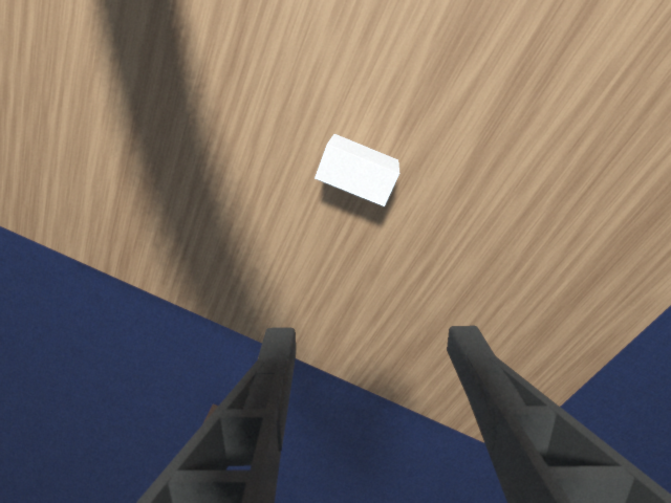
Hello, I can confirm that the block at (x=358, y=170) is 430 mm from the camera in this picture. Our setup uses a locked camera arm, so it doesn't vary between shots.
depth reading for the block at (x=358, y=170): 430 mm.
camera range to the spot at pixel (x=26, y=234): 597 mm.
